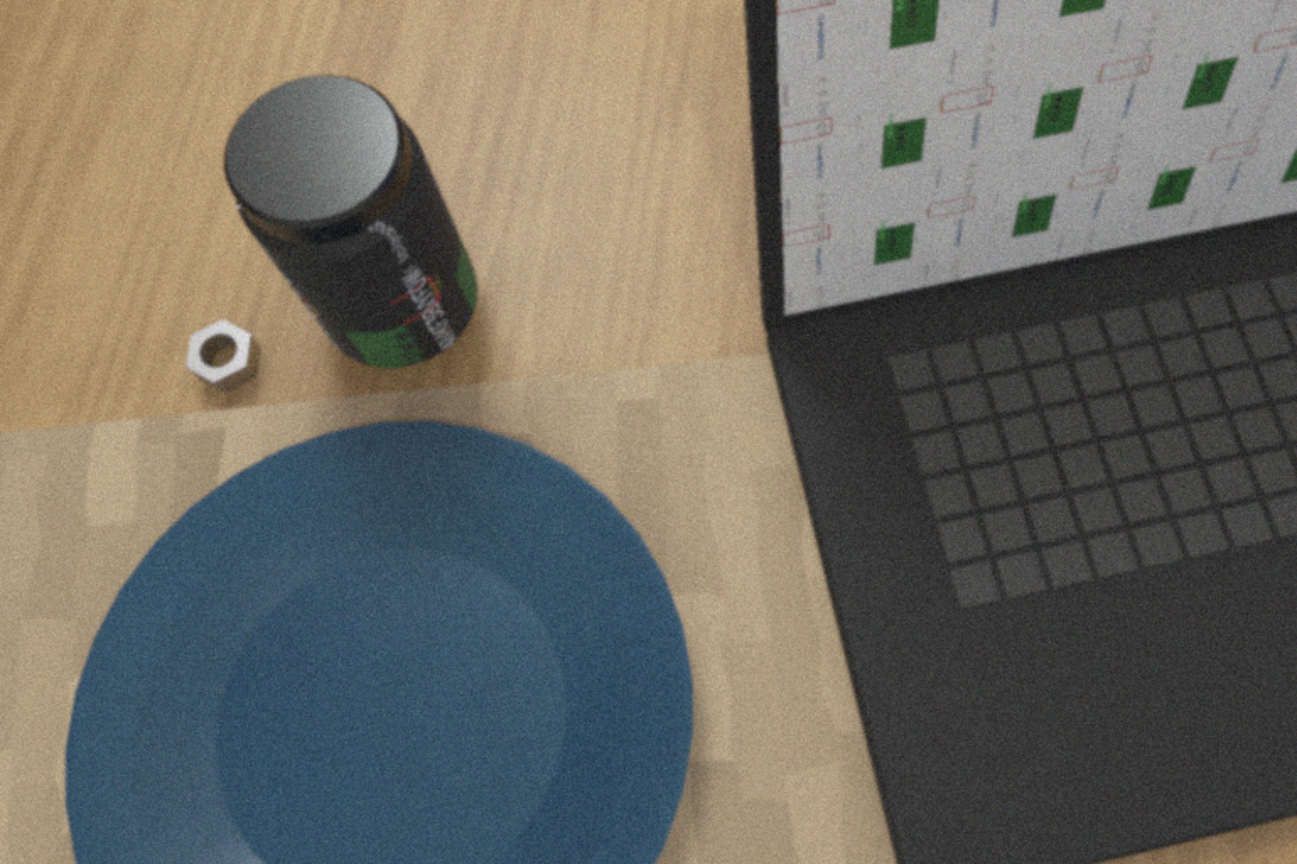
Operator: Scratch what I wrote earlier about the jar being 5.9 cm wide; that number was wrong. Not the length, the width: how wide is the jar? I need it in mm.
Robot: Around 69 millimeters.
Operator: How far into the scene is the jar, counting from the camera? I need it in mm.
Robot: Around 448 millimeters.
